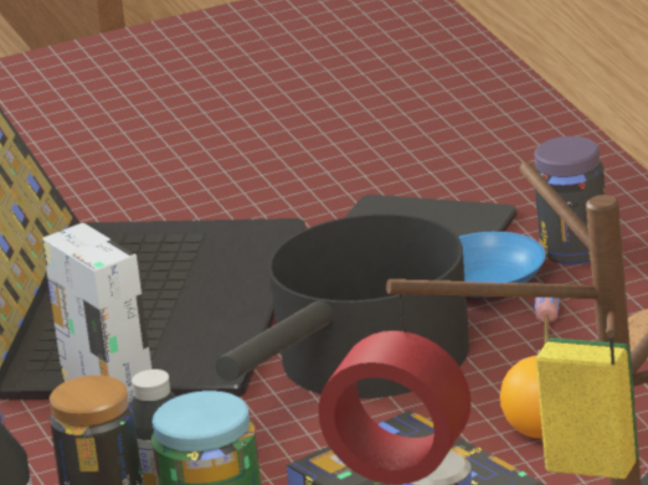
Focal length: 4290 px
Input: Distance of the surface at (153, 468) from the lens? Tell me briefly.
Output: I'd say 3.54 meters.
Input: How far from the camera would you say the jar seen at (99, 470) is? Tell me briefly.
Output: The depth is 3.43 meters.
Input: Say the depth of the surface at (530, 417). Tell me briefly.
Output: That's 3.56 meters.
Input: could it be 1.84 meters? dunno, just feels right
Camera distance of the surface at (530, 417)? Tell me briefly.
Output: About 3.56 meters from the camera.
